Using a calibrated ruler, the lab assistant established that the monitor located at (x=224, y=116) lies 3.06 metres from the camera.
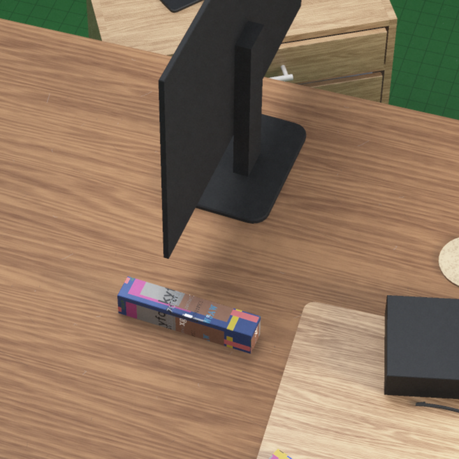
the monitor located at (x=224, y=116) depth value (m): 3.06
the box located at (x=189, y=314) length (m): 0.24
